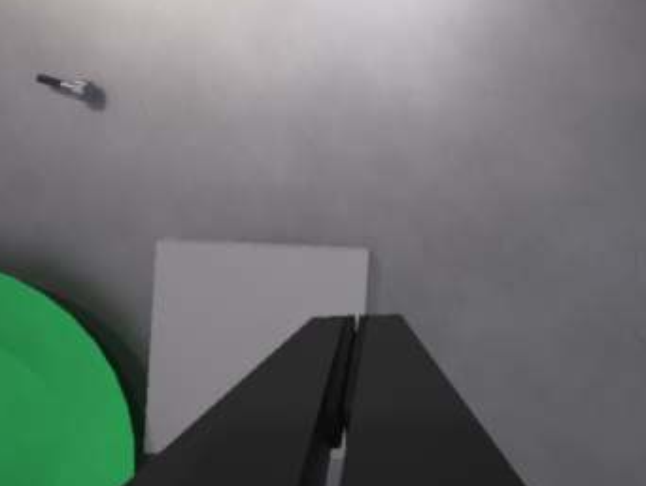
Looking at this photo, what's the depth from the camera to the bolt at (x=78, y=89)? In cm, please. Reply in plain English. The scene depth at the bolt at (x=78, y=89) is 22.1 cm.
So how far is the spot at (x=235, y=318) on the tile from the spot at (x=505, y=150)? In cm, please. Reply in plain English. Straight-line distance, the spot at (x=235, y=318) on the tile to the spot at (x=505, y=150): 14.7 cm.
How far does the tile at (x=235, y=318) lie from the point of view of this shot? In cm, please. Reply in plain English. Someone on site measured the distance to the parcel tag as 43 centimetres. The camera is separated from the tile at (x=235, y=318) by 23.1 cm.
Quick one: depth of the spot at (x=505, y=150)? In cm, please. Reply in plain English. The camera is separated from the spot at (x=505, y=150) by 20.7 cm.
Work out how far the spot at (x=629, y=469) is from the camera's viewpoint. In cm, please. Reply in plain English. The spot at (x=629, y=469) is at a depth of 22.8 cm.
